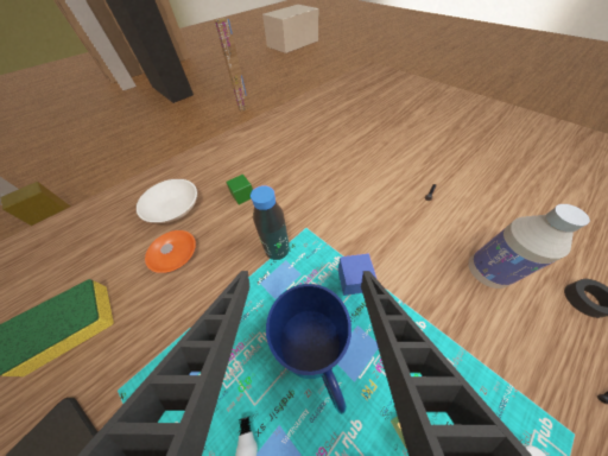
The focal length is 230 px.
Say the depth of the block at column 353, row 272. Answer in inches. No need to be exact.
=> 13 inches
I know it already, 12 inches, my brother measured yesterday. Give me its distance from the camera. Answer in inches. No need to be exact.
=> 12 inches
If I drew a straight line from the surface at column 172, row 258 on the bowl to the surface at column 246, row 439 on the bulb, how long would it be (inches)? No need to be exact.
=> 11 inches
